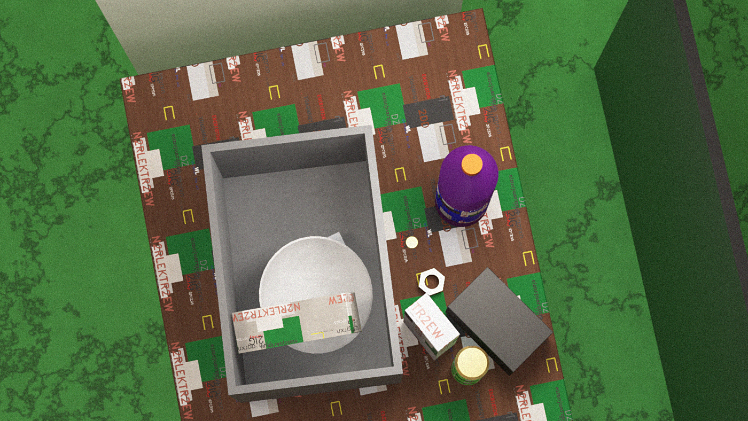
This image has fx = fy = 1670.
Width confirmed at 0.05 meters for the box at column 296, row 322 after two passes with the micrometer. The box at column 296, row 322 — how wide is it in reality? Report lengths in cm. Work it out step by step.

True size = 5.0 cm (as stated)
So the width is 5.0 cm.
